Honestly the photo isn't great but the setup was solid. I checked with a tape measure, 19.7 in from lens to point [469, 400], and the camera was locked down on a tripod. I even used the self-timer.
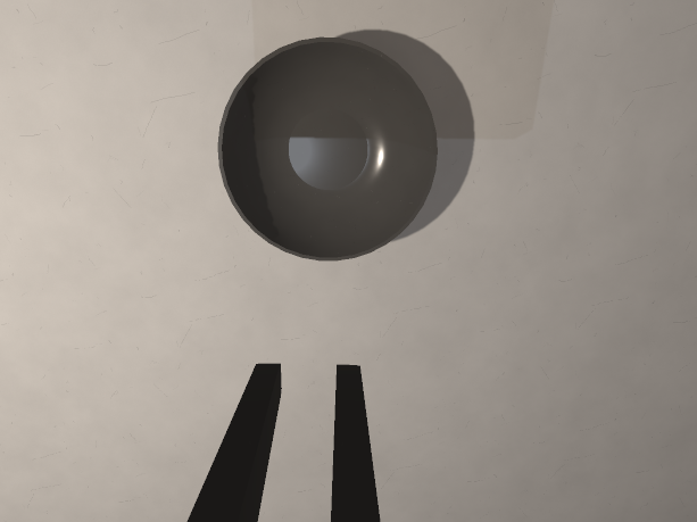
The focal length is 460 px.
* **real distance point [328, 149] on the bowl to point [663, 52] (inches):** 11.4
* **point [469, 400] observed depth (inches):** 19.7
